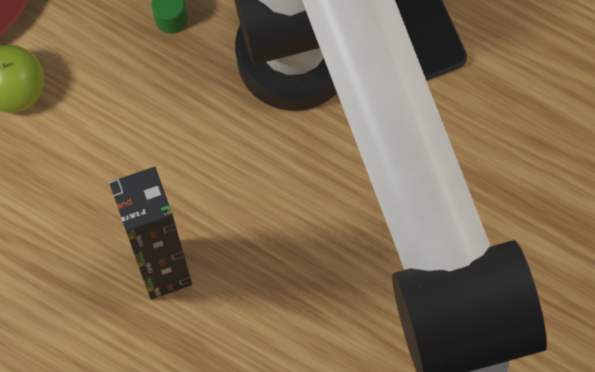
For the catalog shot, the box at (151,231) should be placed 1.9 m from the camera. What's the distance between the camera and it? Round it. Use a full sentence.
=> Measured from the camera, the box at (151,231) is 1.7 m away.
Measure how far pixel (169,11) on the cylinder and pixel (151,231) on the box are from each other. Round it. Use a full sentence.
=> Between pixel (169,11) on the cylinder and pixel (151,231) on the box, the distance is 0.3 m.
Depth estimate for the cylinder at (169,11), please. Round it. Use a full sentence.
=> The z-distance from the camera to the cylinder at (169,11) is 1.9 m.
